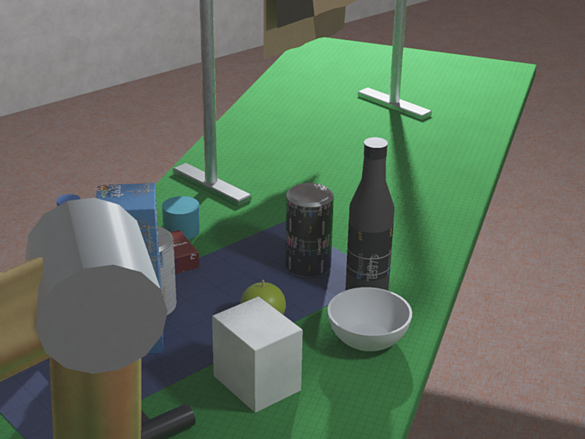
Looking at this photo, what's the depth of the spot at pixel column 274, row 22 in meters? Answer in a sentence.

In camera coordinates, the spot at pixel column 274, row 22 has a depth of 1.684 meters.

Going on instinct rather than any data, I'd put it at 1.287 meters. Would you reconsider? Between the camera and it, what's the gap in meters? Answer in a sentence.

The depth of the spot at pixel column 274, row 22 is 1.684 meters.

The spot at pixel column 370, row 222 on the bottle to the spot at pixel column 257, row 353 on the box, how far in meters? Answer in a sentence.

The Euclidean distance from the spot at pixel column 370, row 222 on the bottle to the spot at pixel column 257, row 353 on the box measures 0.267 meters.

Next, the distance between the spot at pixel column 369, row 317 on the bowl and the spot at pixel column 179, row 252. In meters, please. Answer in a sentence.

Measured in 3D, the distance from the spot at pixel column 369, row 317 on the bowl to the spot at pixel column 179, row 252 is 0.294 meters.

